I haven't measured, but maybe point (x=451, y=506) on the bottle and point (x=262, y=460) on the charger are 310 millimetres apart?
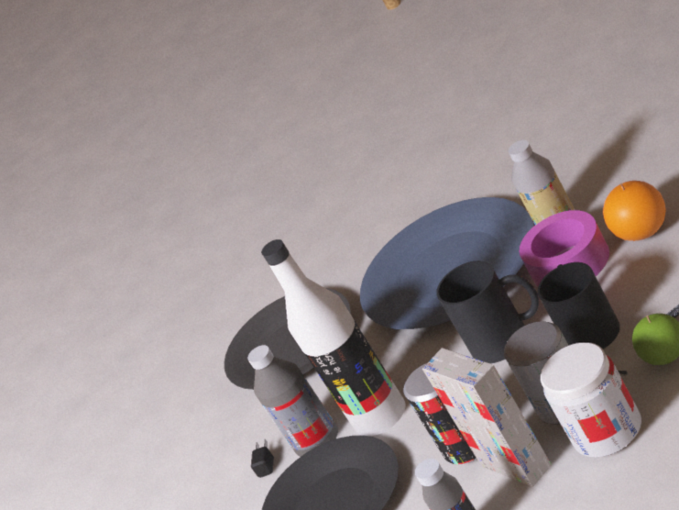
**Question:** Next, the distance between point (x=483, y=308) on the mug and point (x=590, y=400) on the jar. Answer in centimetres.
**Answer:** About 27 cm.

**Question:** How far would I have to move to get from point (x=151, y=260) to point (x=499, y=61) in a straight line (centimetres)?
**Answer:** About 65 cm.

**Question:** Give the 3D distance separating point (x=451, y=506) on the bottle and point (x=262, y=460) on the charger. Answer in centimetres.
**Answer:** About 39 cm.

